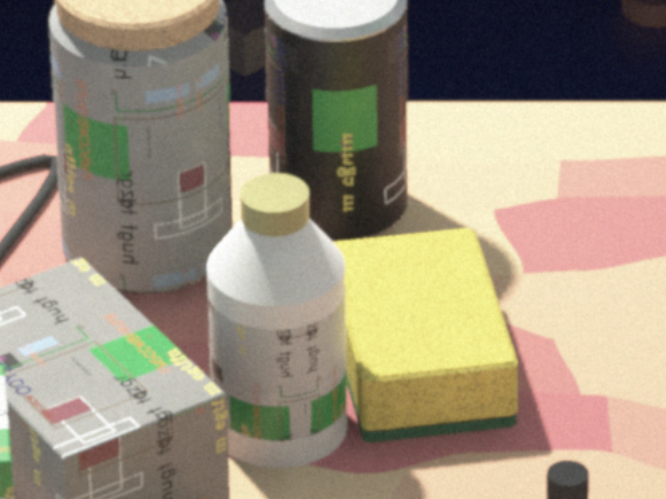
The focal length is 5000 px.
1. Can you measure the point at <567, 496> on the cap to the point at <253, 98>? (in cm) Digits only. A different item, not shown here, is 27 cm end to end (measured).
152
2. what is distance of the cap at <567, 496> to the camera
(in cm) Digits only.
218
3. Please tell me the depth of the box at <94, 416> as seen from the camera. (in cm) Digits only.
215
